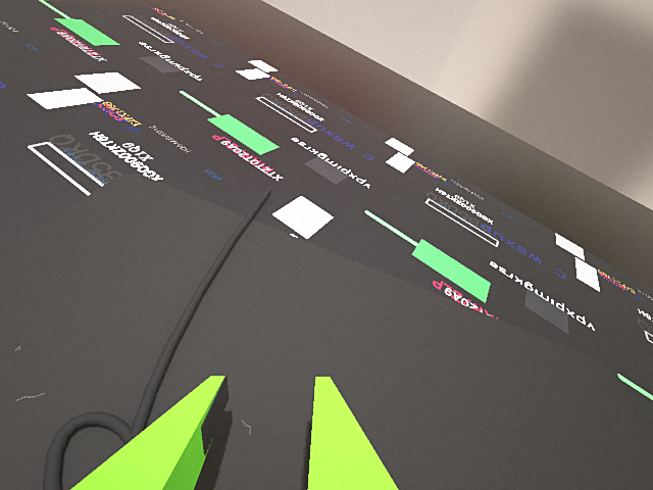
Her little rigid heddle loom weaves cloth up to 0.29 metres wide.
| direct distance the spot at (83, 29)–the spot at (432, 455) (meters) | 0.58 |
